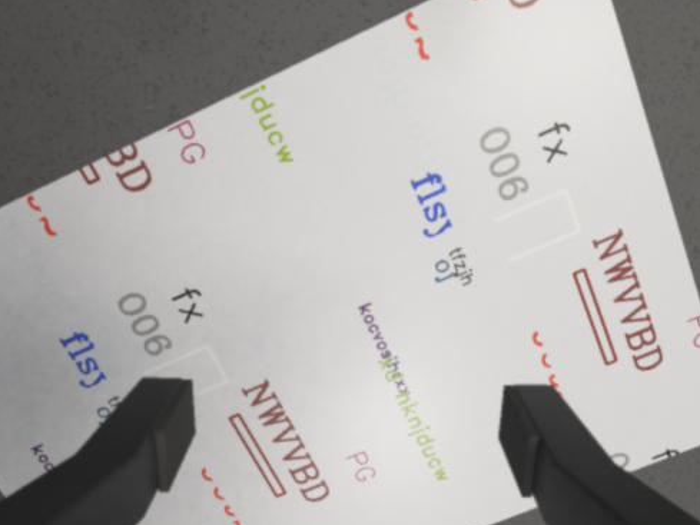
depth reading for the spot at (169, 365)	24 centimeters.
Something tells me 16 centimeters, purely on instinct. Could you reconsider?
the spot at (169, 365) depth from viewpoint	24 centimeters.
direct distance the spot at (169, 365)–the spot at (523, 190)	15 centimeters.
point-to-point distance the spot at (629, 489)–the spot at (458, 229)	14 centimeters.
